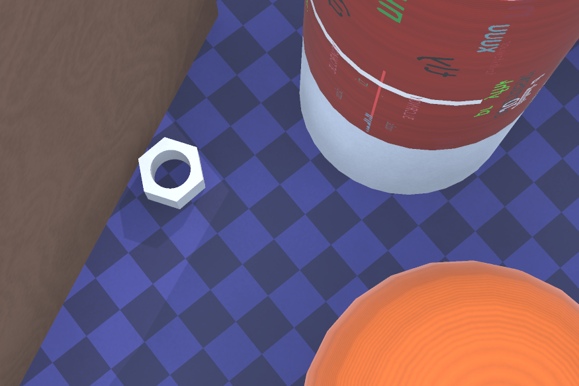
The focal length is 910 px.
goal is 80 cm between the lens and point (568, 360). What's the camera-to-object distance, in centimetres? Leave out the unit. 17.7
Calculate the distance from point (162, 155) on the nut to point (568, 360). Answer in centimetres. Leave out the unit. 12.2
